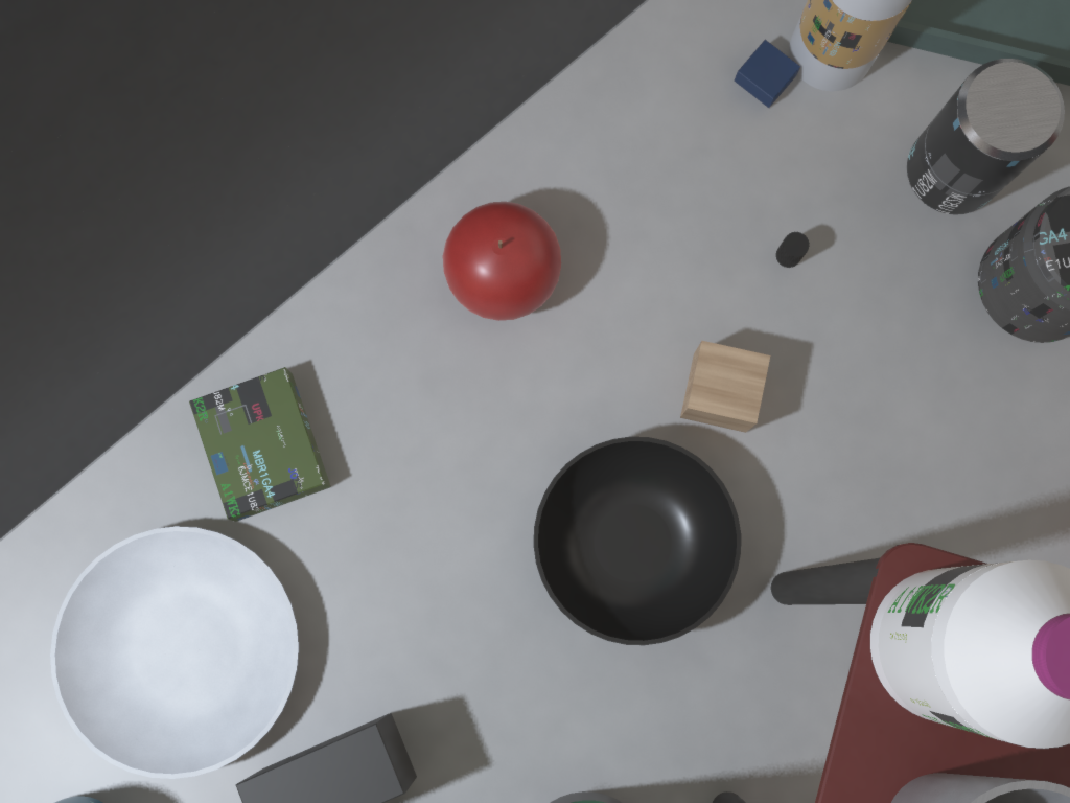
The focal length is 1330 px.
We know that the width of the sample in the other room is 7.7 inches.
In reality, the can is 2.5 inches wide.
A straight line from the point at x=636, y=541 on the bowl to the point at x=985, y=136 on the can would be 13.3 inches long.
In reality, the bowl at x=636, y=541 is 5.2 inches wide.
